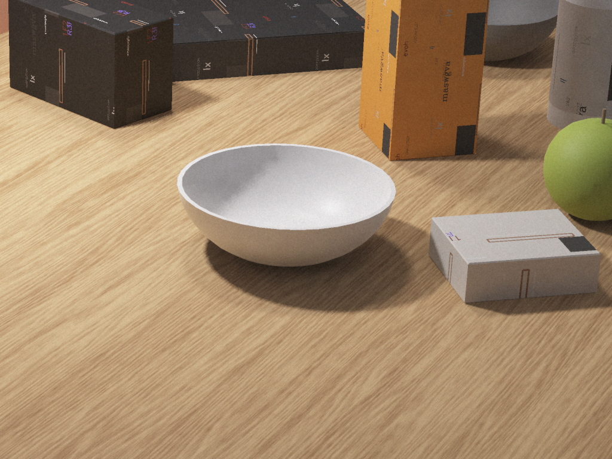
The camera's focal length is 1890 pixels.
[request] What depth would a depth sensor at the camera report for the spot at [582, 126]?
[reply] 126.8 cm.
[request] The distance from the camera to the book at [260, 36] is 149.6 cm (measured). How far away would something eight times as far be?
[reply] That comes to 1196.8 cm.
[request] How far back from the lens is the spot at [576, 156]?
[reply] 124.1 cm from the camera.
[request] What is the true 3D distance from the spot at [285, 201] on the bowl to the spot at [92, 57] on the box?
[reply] It comes to 21.7 cm.
